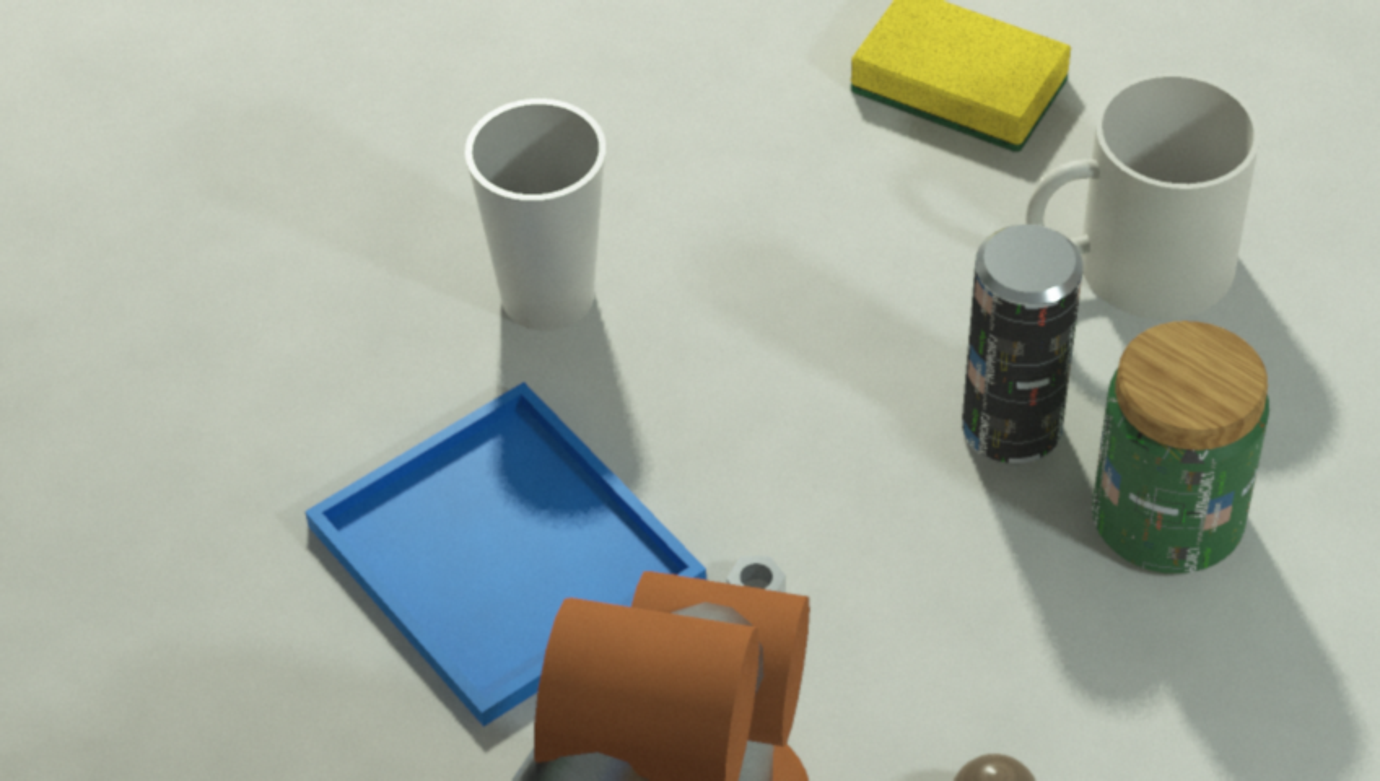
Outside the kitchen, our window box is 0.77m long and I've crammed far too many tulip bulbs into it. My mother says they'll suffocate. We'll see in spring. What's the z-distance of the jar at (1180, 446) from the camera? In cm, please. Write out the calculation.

Physical size ~ 7.6 cm
Opposite edges: (1103, 431), (1258, 462)
Size in the image = sqrt((1258 - 1103)**2 + (462 - 431)**2) = 158 px
Focal length ~ 2960 px
Depth = focal length * physical size / size in the image = 2960 * 7.6 / 158 = 142.4 cm
